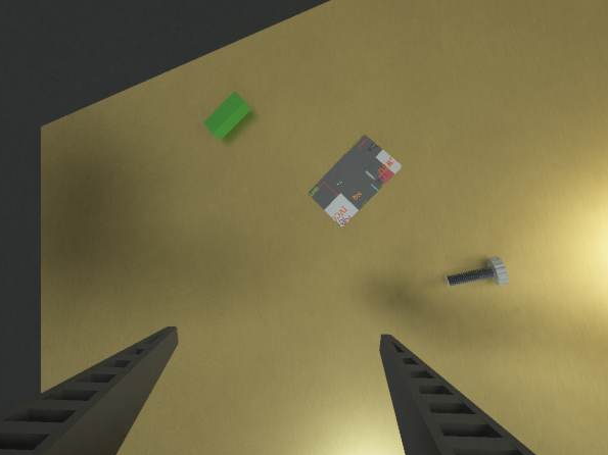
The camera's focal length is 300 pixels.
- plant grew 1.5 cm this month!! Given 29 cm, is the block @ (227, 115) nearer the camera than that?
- No
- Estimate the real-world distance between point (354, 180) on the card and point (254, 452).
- 30 cm
